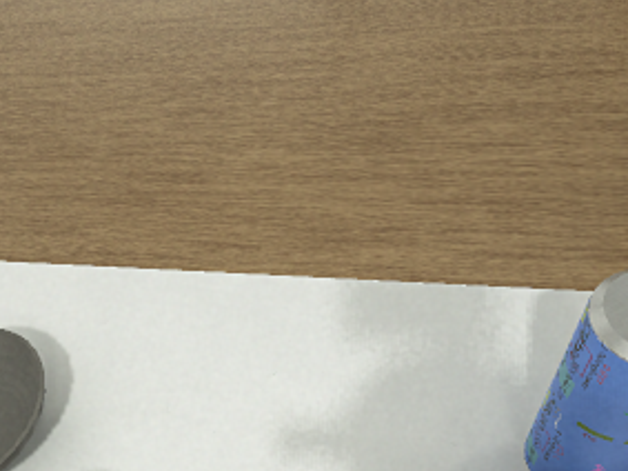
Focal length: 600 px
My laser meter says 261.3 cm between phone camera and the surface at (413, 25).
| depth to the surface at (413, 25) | 261.3 cm |
